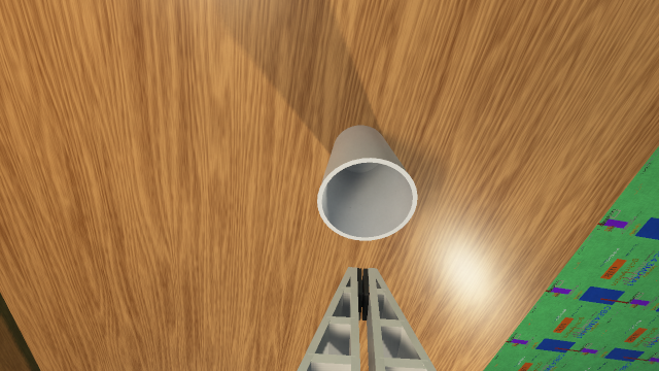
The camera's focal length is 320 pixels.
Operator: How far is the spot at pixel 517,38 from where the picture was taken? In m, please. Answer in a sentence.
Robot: I'd estimate 0.233 meters.
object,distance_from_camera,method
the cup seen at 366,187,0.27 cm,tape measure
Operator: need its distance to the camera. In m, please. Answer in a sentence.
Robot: Roughly 0.271 meters. The 0.27 cm figure must have the wrong number or unit.
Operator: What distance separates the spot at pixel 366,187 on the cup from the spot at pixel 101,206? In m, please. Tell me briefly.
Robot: 0.259 meters or so.
